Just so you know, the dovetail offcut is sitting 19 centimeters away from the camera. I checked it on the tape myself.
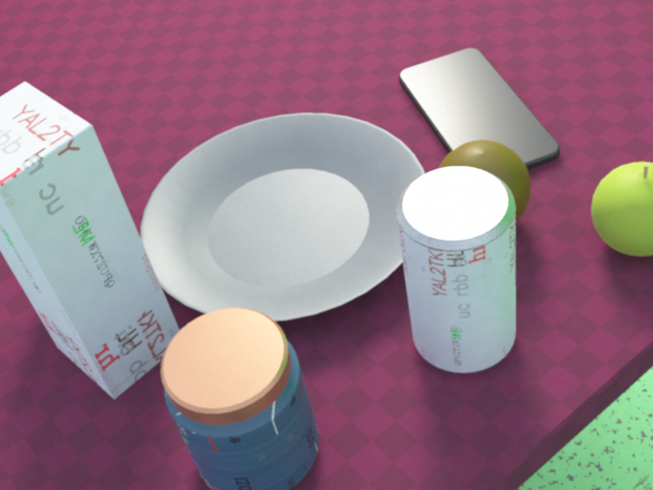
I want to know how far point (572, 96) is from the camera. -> 75.5 centimeters.
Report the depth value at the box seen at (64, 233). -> 52.2 centimeters.
